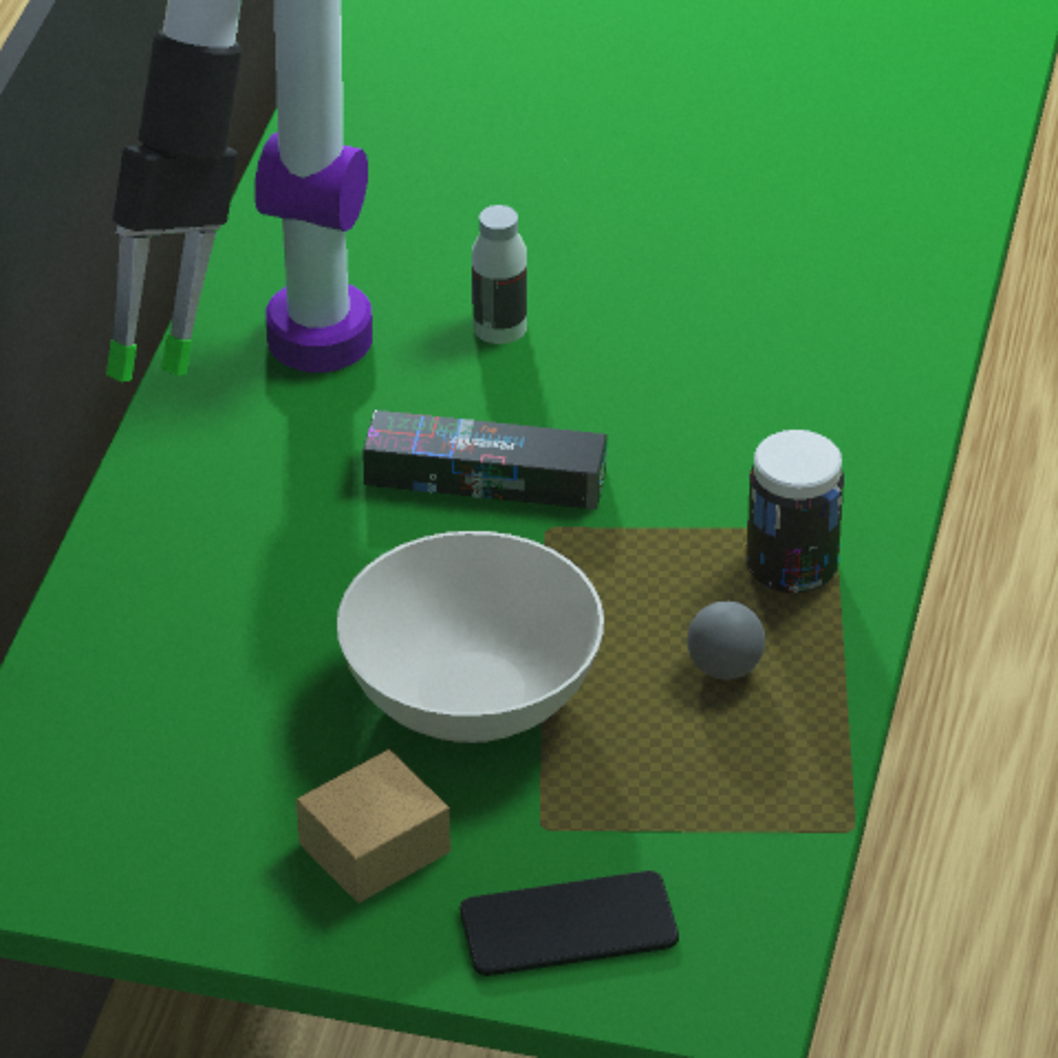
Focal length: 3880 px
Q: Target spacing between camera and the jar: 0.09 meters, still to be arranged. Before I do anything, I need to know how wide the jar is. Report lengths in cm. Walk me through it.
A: Depth ≈ 284.6 cm
Opposite edges: (748, 508), (840, 514)
Apparent size = √((840 − 748)² + (514 − 508)²) = 92 px
True size = depth × apparent size ÷ focal length = 284.6 × 92 ÷ 3880 = 6.7 cm
